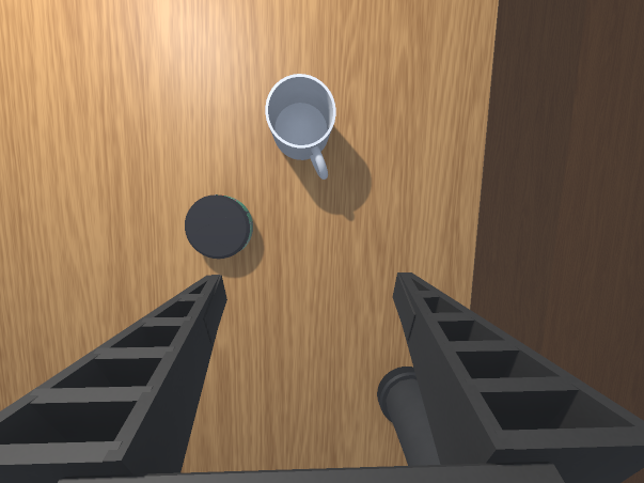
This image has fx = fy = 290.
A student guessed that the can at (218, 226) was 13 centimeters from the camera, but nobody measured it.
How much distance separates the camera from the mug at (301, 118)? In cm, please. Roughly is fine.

40 centimeters

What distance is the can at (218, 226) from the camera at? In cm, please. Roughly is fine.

38 centimeters

